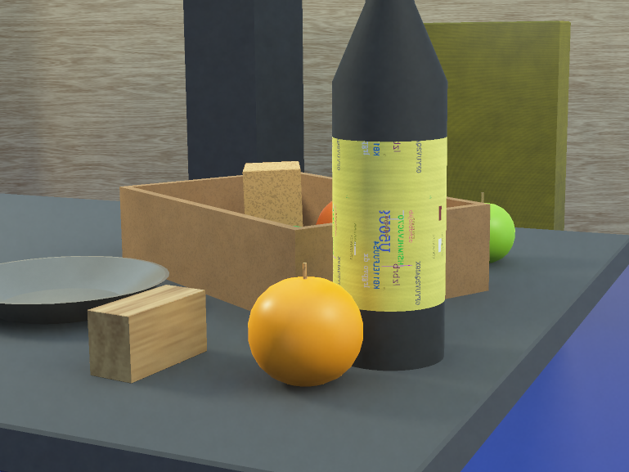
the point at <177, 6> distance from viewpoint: 168.1 inches.
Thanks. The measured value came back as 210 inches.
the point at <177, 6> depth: 210 inches.
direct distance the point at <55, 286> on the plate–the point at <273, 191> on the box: 10.1 inches.
